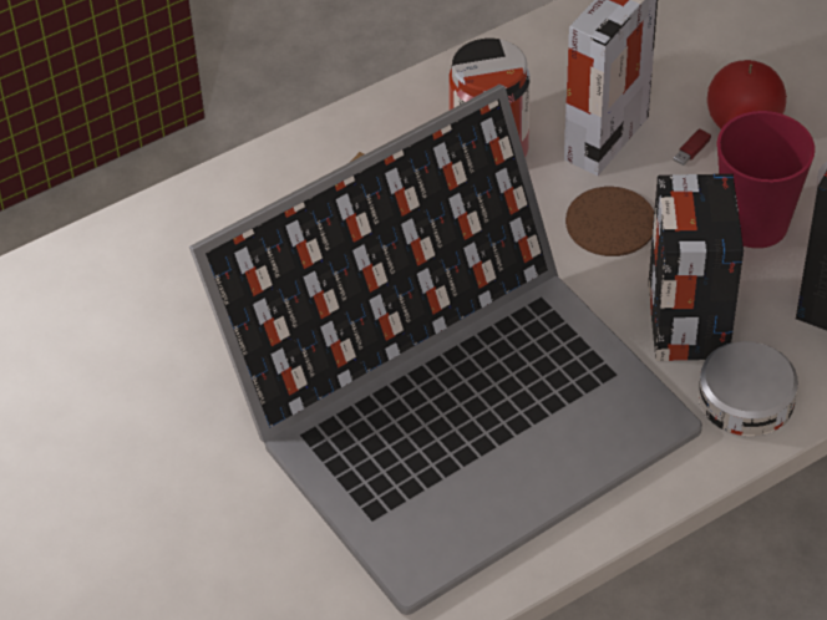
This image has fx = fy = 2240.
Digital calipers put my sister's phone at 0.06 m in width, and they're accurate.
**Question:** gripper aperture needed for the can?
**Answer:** About 0.08 m.

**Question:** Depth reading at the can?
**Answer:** About 1.95 m.

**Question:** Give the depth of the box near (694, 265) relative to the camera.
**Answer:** About 1.91 m.

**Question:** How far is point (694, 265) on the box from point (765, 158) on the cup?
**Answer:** About 0.23 m.

